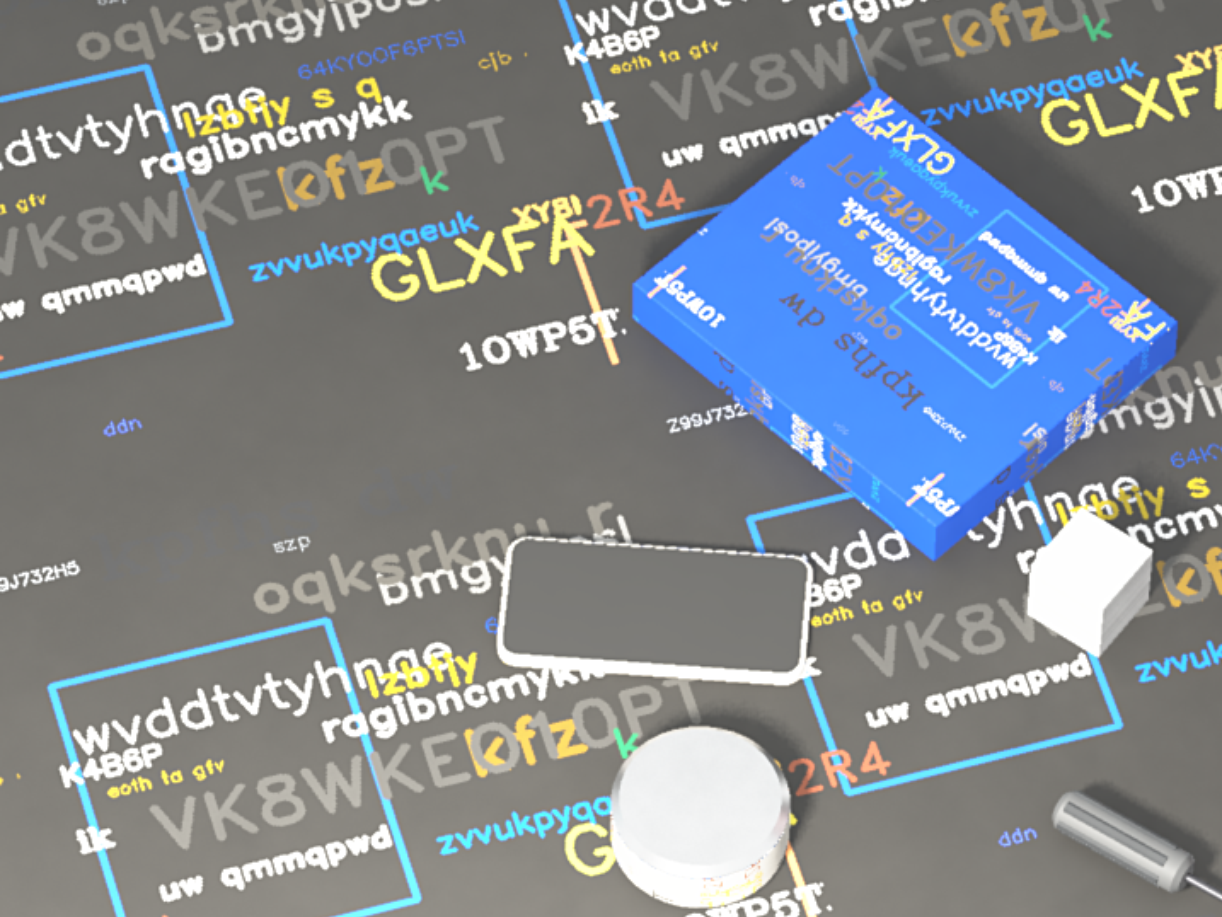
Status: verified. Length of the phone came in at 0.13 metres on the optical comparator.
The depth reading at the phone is 3.75 metres.
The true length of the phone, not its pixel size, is 0.13 metres.
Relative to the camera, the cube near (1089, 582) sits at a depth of 3.73 metres.
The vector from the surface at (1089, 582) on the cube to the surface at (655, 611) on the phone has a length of 0.19 metres.
